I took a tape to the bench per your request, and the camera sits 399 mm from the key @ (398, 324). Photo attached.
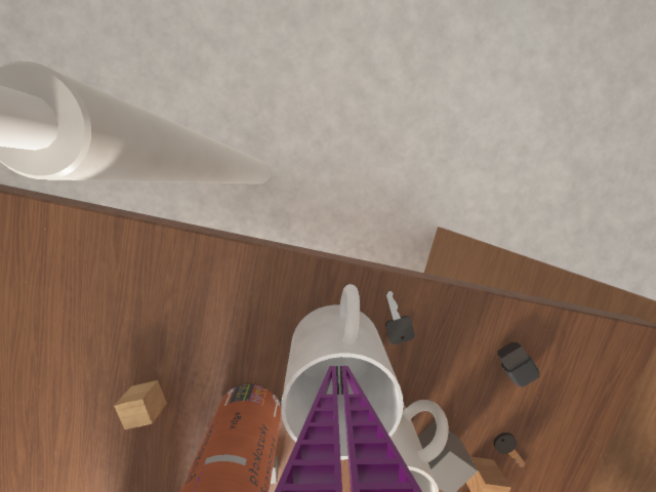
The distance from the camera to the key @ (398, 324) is 399 mm.
